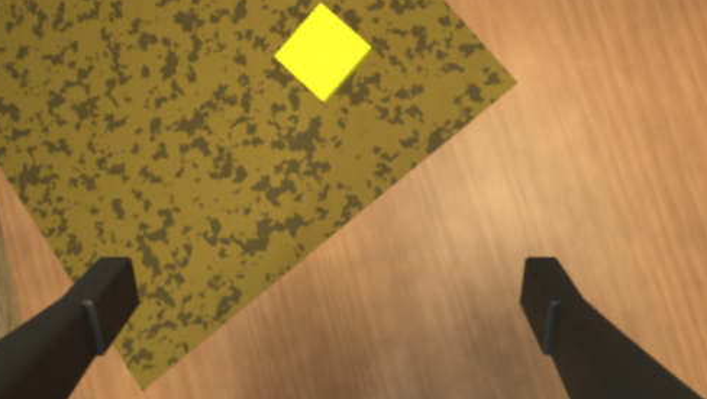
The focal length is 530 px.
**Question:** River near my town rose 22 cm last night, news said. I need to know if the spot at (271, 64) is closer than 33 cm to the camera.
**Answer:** No

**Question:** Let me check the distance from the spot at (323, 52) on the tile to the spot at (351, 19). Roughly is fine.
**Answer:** They're about 3 cm apart.

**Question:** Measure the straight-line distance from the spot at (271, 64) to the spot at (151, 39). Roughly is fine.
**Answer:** approx 11 cm

